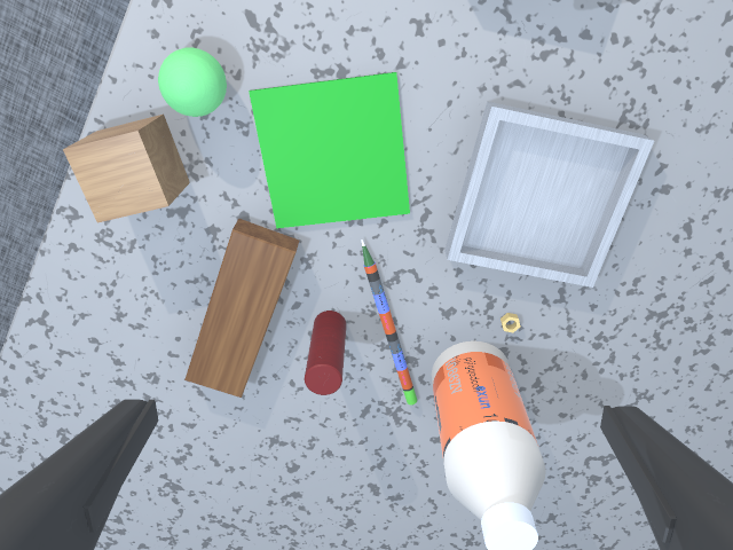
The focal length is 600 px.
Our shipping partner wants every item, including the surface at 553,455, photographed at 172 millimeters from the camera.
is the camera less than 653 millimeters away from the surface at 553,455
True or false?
True
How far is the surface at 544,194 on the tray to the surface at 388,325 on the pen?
147 millimeters
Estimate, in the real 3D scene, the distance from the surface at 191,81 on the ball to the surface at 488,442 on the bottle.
277 millimeters
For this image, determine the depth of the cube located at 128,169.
357 millimeters
